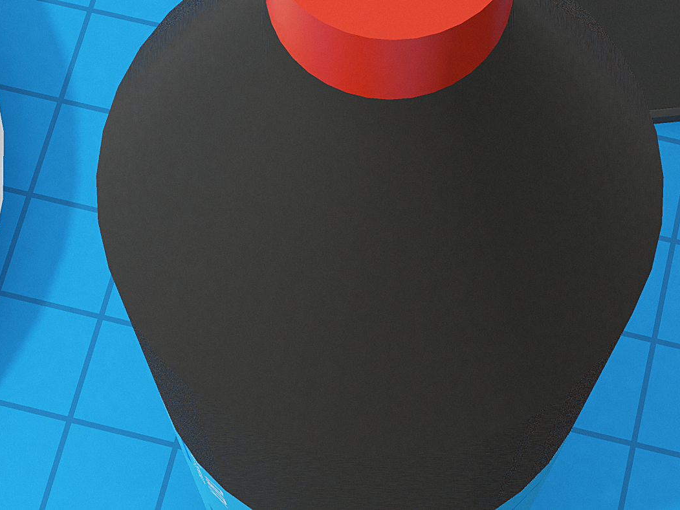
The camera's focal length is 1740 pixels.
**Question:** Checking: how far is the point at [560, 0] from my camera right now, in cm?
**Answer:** That's 25.7 cm.

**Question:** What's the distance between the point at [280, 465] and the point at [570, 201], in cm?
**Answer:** 6.8 cm

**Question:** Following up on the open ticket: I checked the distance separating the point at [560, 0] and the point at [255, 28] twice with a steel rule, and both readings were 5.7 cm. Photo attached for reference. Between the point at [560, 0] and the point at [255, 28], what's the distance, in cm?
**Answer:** That's given as 5.7 cm.

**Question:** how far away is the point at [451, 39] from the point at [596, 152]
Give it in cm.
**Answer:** I get 5.5 cm.

